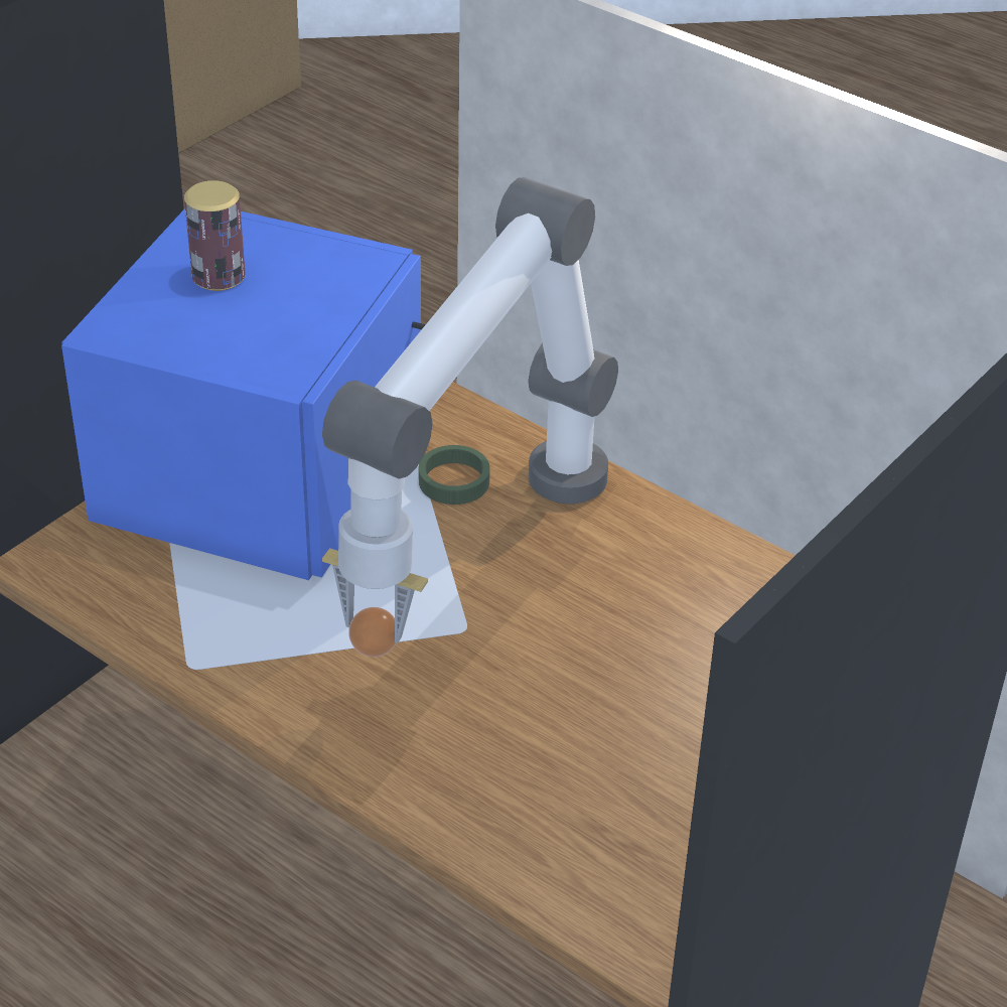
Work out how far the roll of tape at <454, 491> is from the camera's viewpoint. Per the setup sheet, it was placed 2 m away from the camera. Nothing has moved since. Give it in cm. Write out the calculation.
Distance from the camera = 200.0 cm (given)
There's nothing to calculate: the depth is 200.0 cm.
